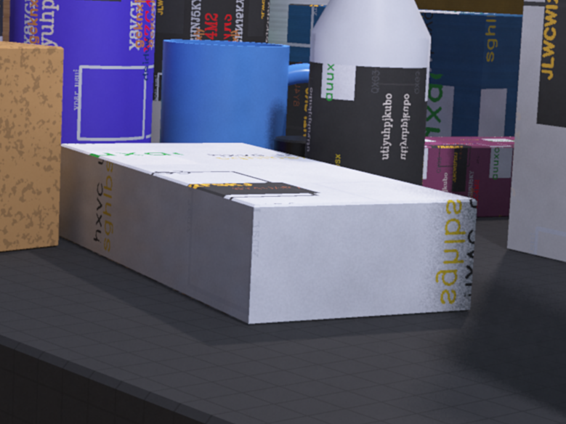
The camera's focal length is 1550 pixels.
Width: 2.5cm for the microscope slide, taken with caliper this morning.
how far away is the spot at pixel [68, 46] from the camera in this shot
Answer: 72.5cm.
